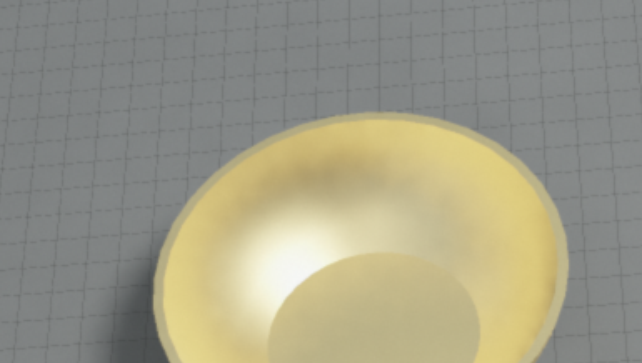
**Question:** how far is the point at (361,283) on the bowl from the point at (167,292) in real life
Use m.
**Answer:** 0.064

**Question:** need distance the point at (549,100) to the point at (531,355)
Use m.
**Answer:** 0.128

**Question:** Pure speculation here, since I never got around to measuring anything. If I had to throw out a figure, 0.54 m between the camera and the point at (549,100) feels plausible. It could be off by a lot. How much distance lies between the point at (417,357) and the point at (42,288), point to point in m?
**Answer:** 0.124

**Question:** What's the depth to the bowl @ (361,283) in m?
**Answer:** 0.804

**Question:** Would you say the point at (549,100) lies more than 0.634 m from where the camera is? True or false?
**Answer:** true

